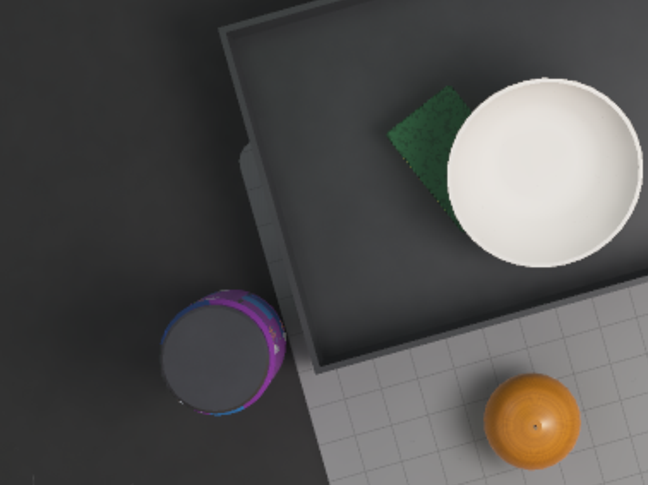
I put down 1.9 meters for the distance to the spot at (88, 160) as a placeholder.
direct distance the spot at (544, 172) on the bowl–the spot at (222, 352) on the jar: 0.3 meters
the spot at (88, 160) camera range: 1.6 meters
